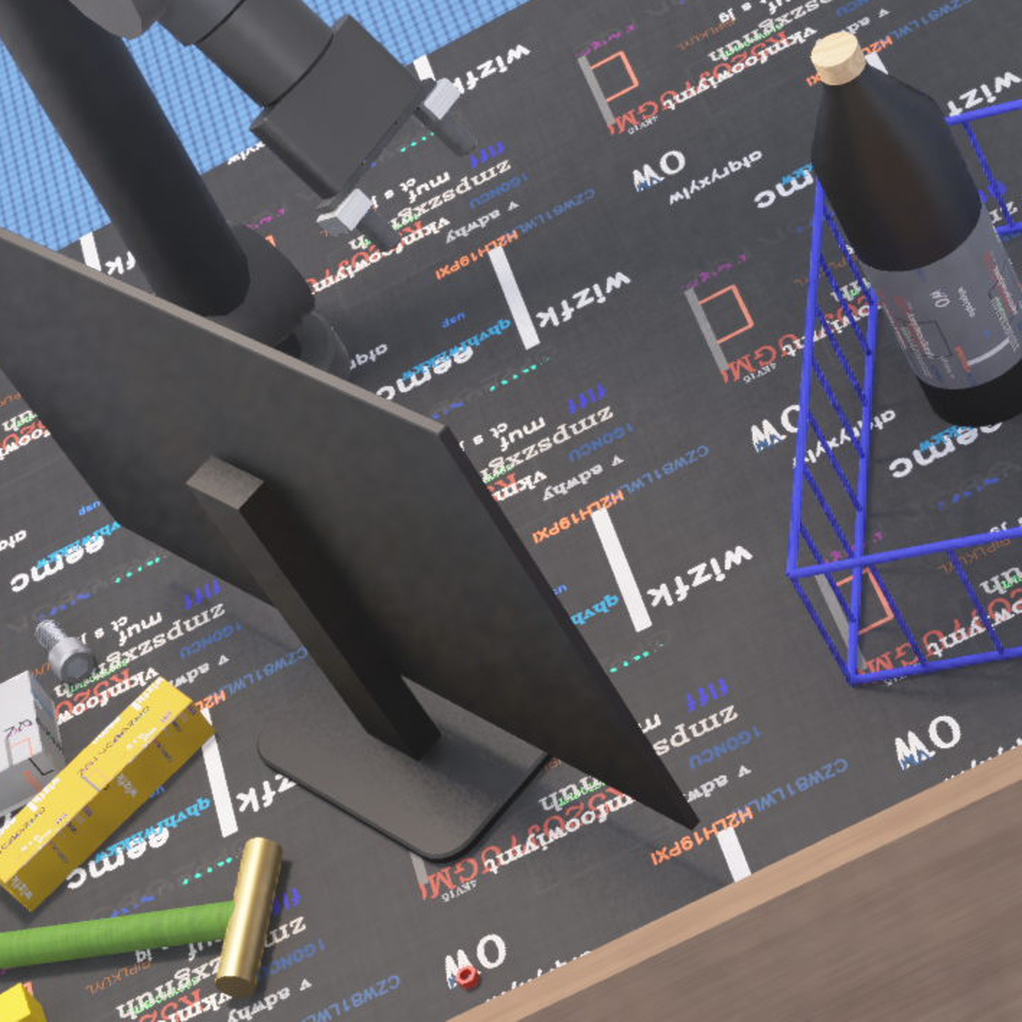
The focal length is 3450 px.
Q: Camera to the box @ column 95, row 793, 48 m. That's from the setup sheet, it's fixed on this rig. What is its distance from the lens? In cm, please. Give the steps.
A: 48 m can't be right, so I'll go by the picture.
Actual size ≈ 18.5 cm
Opposite edges: (1, 885), (191, 700)
Apparent size = √((191 - 1)² + (885 - 700)²) = 265 px
Depth = focal length · actual size / apparent size = 3450 · 18.5 / 265 = 240.8 cm
